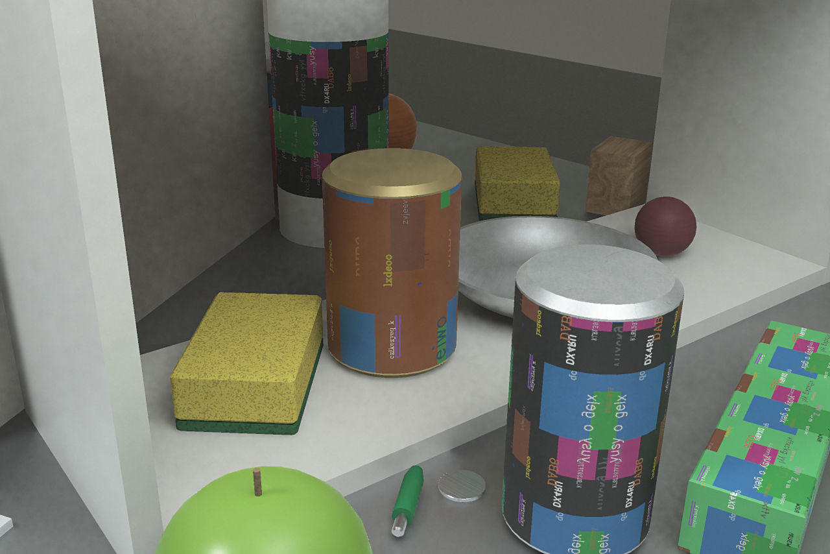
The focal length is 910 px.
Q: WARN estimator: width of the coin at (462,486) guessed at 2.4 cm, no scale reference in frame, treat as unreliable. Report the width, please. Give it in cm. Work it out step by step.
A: Depth ≈ 42.8 cm
Opposite edges: (438, 485), (485, 485)
Span in the image = 485 - 438 = 47 px
Real span = depth × span in the image / focal length = 42.8 × 47 / 910 = 2.2 cm
